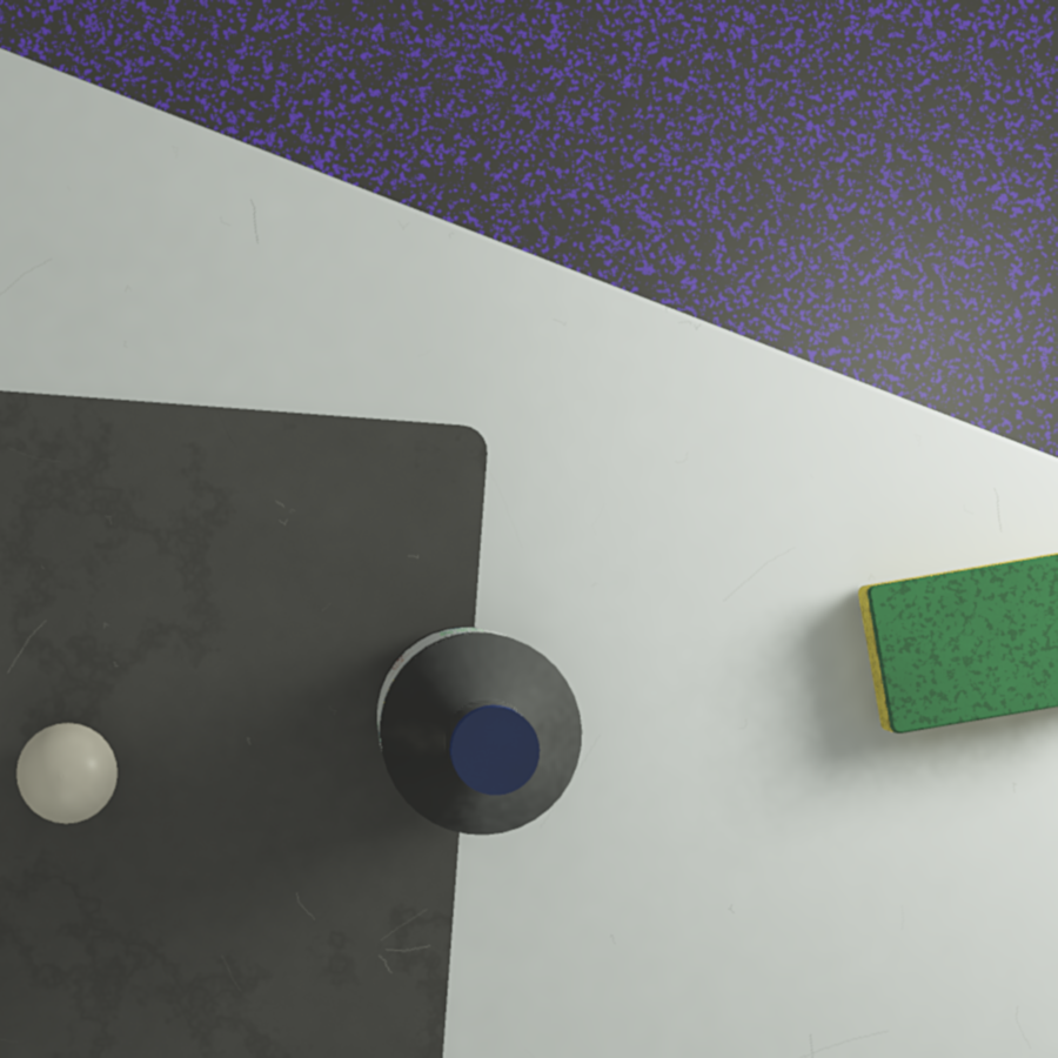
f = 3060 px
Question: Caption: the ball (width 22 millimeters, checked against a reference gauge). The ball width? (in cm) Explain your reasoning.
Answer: Actual size ≈ 2.2 cm, as given
No estimate is needed, so the answer is 2.2 cm.
